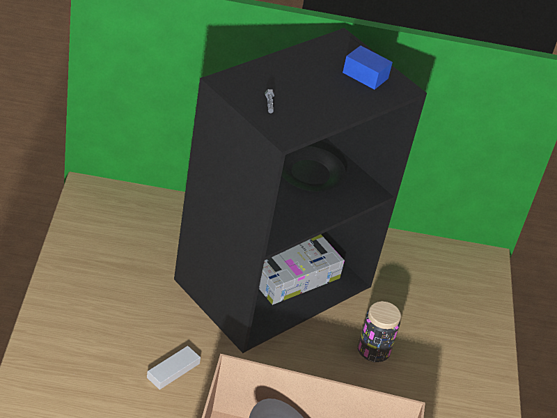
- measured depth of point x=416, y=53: 255 cm
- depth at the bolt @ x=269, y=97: 225 cm
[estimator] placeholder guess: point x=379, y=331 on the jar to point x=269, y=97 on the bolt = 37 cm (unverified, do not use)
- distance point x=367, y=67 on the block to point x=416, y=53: 26 cm
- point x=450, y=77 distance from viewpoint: 258 cm
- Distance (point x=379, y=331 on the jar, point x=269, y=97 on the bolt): 57 cm
